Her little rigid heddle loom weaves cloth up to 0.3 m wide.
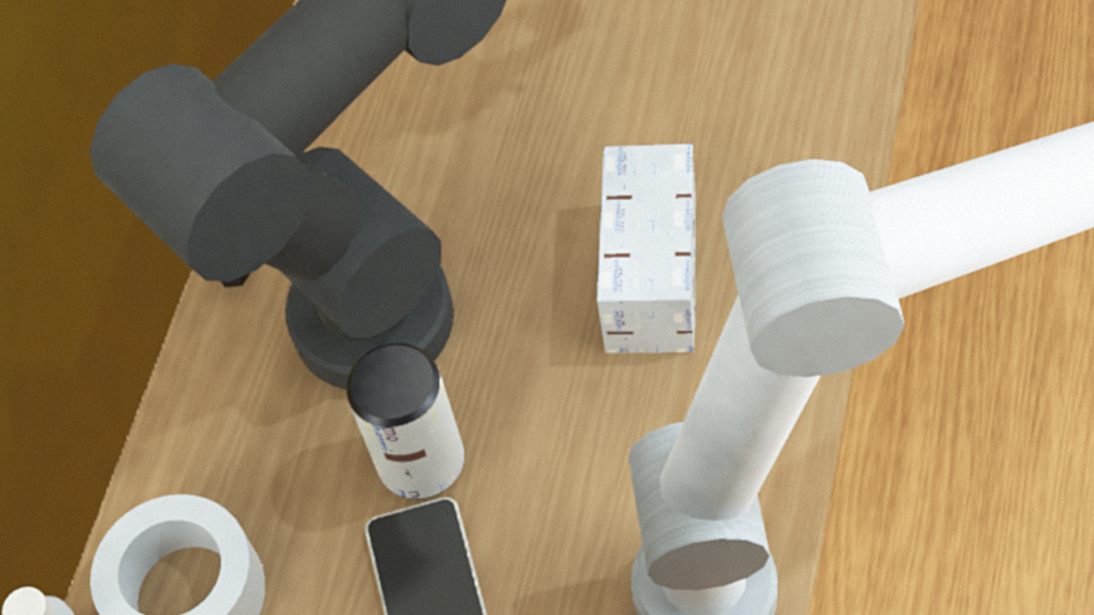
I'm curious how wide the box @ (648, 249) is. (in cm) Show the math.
Distance ≈ 131.7 cm
Edge pixels: (600, 249), (694, 249)
Span in pixels = 694 - 600 = 94 px
Focal length ≈ 1810 px
Physical span = distance × span in pixels / focal length = 131.7 × 94 / 1810 = 6.8 cm
